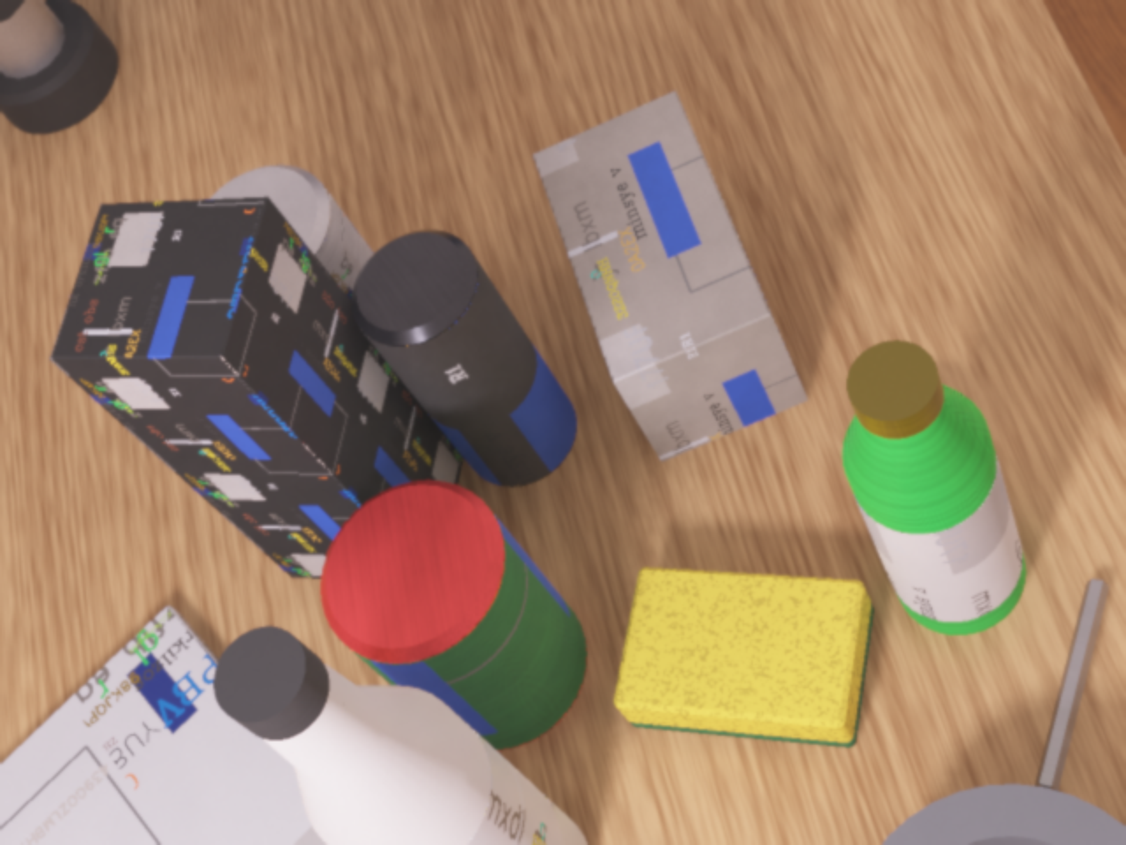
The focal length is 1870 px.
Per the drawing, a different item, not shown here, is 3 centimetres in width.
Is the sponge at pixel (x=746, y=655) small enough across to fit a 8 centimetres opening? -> yep
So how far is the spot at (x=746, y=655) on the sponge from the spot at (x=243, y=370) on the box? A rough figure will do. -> 22 centimetres
